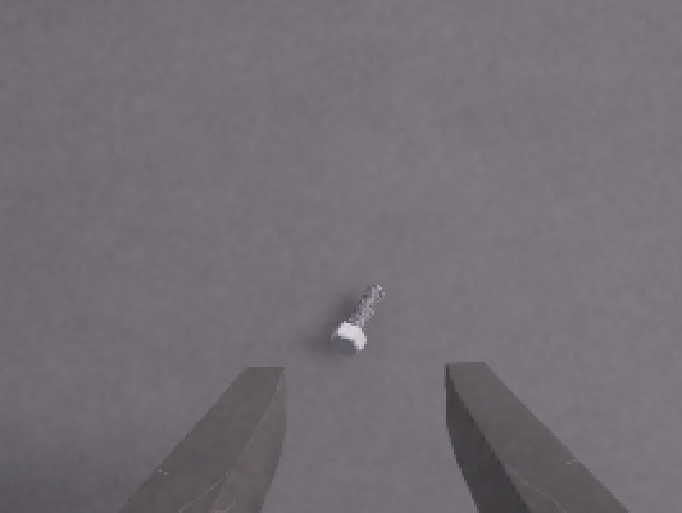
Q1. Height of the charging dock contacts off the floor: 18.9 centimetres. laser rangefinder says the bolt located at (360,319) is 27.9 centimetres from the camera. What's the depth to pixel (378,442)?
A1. 25.3 centimetres.

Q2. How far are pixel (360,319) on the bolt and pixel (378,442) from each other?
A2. 4.6 centimetres.

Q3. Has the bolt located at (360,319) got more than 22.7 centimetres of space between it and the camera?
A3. Yes.

